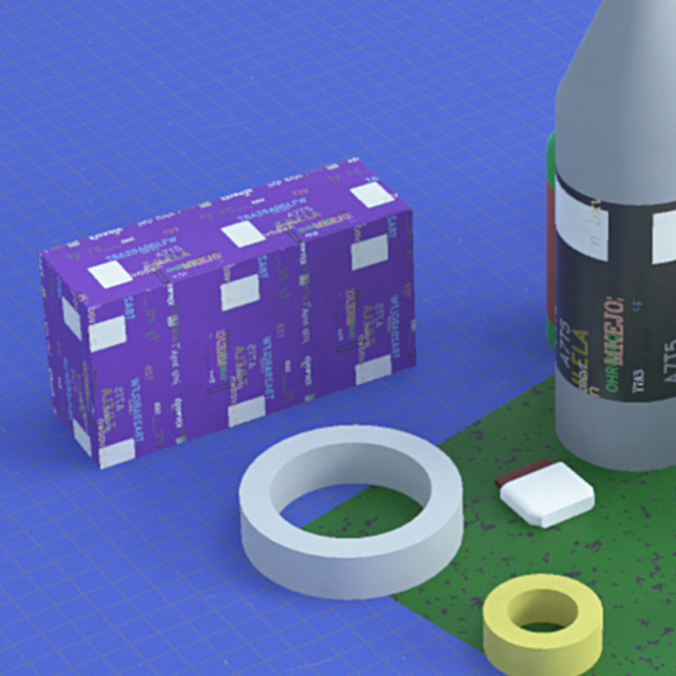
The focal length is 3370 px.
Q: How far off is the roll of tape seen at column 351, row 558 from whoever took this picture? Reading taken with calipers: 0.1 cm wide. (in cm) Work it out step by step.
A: 0.1 cm can't be right, so I'll go by the picture.
Actual size ≈ 10.2 cm
Edge pixels: (241, 512), (461, 512)
Size in pixels = 461 - 241 = 220 px
Distance from the camera = focal length · actual size / size in pixels = 3370 · 10.2 / 220 = 156.2 cm
